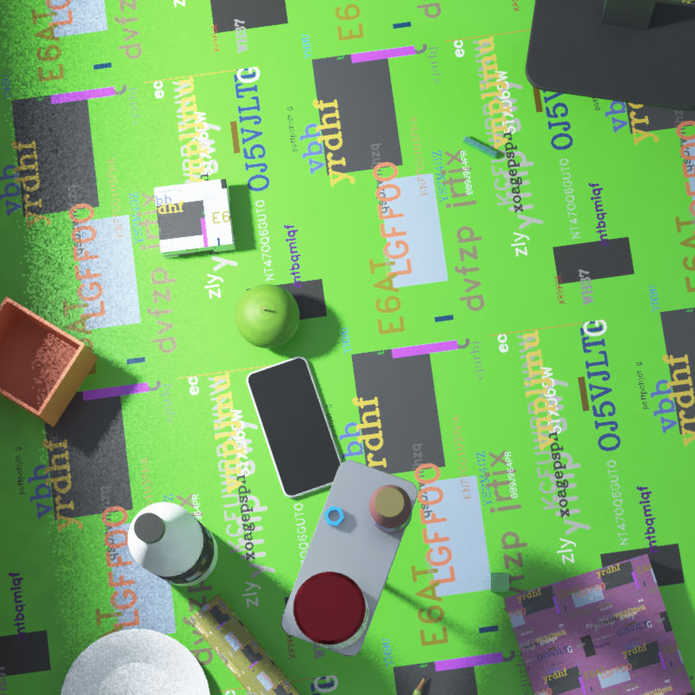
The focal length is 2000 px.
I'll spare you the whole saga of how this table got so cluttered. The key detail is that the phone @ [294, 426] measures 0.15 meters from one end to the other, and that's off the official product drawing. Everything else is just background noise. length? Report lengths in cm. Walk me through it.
Actual size ~ 15.0 cm (from the question)
There's nothing to calculate: the length is 15.0 cm.
